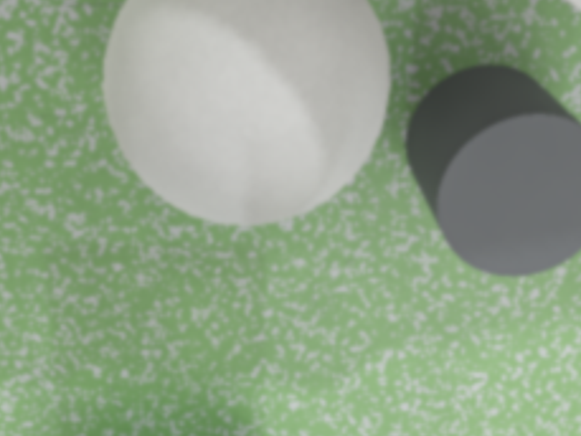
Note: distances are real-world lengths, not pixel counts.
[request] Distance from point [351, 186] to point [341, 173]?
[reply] roughly 3.7 centimeters
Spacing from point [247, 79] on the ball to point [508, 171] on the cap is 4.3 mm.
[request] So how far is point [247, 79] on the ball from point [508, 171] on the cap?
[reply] About 4.3 centimeters, going by the photo. Is 4.3 mm a typo?
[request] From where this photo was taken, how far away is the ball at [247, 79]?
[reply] roughly 11.8 centimeters
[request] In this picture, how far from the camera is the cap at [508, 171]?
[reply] roughly 14 centimeters
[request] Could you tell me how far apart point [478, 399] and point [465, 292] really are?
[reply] roughly 2.4 centimeters
